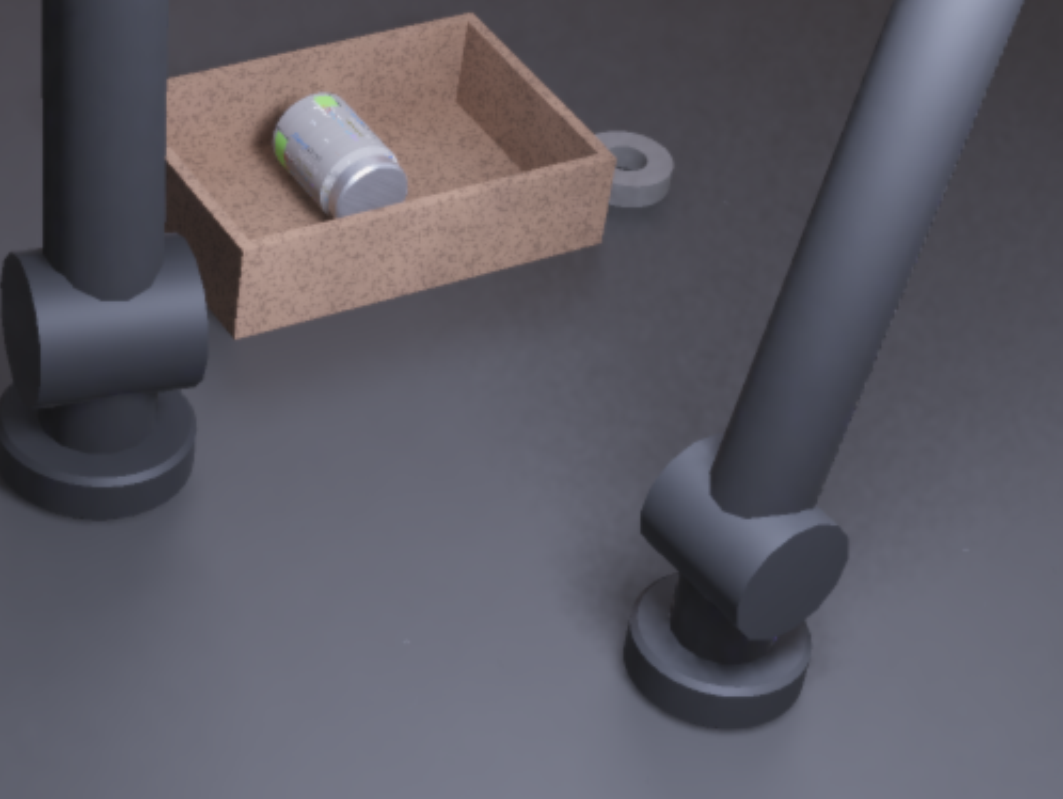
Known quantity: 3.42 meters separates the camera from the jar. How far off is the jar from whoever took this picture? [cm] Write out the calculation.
Depth ≈ 342.0 cm (from the question)
Answer: 342.0 cm
